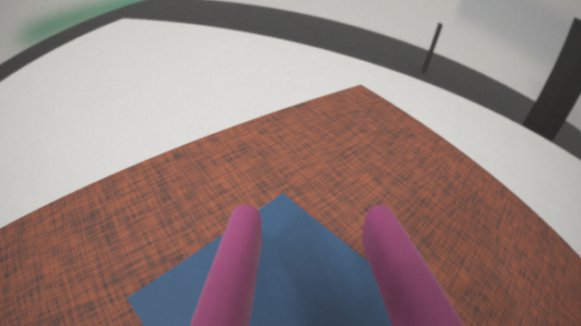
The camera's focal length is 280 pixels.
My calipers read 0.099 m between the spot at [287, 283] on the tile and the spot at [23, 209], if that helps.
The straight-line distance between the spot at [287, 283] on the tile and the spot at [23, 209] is 0.099 m.
